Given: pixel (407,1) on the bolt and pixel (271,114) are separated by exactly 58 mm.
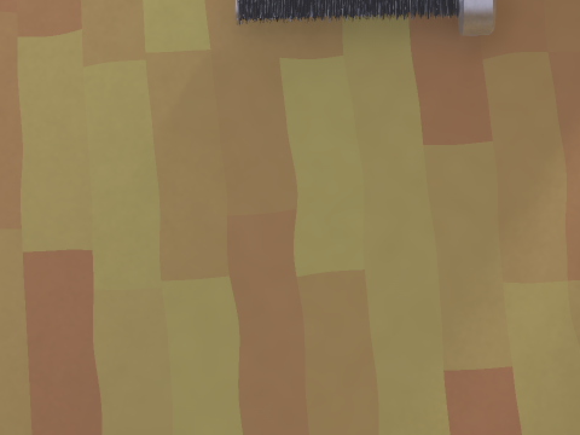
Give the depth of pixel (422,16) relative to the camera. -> 548 mm.
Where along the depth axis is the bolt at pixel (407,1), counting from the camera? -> 543 mm.
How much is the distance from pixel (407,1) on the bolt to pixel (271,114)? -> 58 mm.
